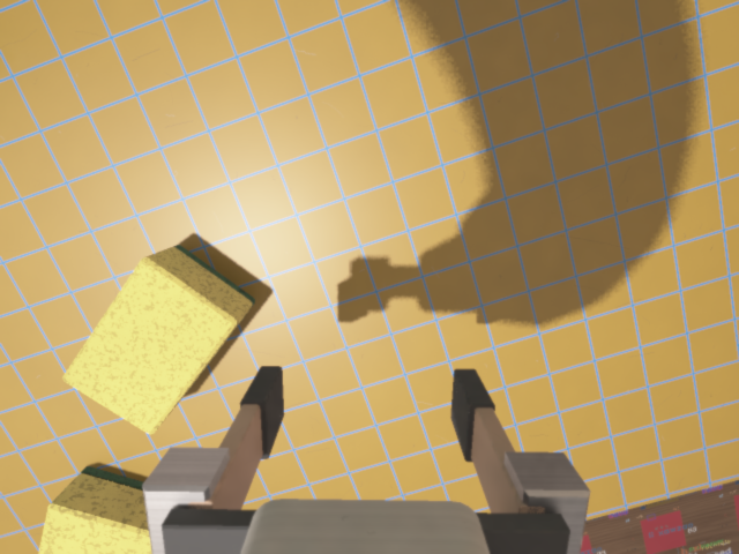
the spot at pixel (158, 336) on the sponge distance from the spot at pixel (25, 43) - 16.9 cm.
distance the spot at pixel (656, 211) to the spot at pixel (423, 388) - 17.4 cm.
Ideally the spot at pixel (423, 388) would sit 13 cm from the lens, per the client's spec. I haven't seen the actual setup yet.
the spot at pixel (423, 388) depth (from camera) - 26.7 cm.
